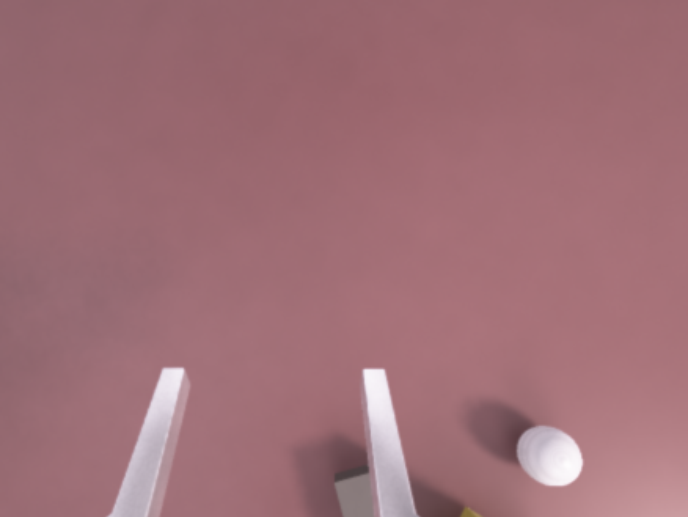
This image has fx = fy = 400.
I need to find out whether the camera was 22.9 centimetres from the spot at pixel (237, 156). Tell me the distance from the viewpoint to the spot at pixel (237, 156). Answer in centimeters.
About 28.1cm
